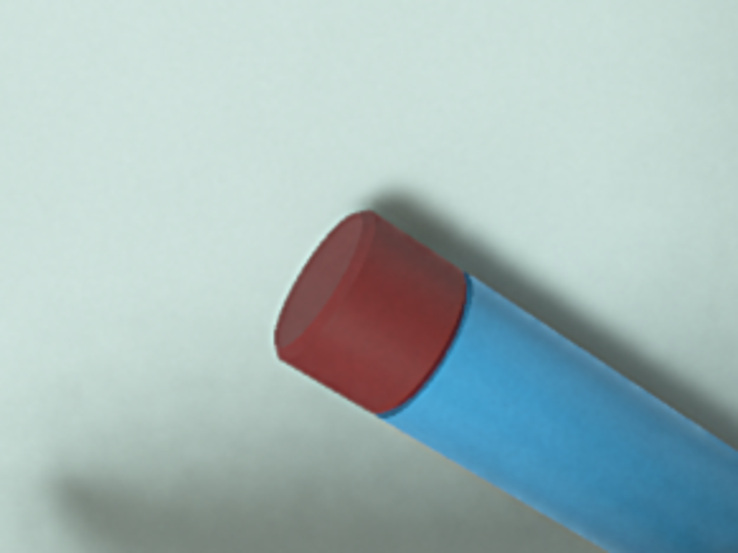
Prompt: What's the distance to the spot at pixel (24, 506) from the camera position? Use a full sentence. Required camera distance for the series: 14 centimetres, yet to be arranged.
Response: The spot at pixel (24, 506) has a depth from the camera of 15.5 centimetres.

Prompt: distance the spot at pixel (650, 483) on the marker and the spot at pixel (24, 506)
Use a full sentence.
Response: A straight line from the spot at pixel (650, 483) on the marker to the spot at pixel (24, 506) would be 8.2 centimetres long.

